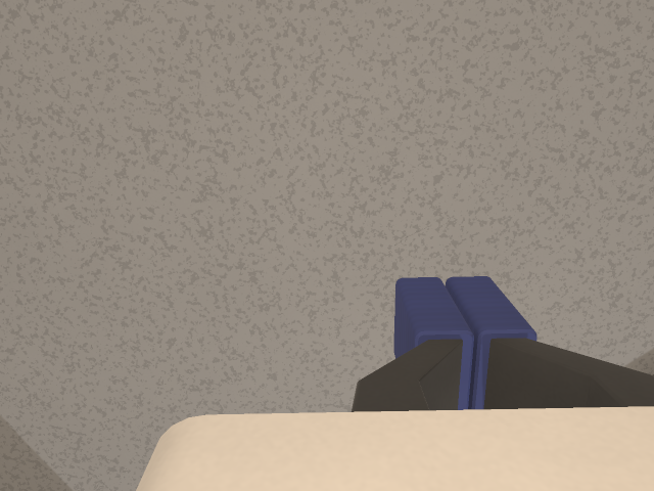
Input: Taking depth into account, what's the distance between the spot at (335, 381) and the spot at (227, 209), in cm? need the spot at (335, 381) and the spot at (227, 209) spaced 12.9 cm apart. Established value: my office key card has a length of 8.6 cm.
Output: approx. 10.2 cm
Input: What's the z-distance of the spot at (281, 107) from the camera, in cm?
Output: approx. 21.1 cm
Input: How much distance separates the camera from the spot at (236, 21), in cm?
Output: approx. 20 cm
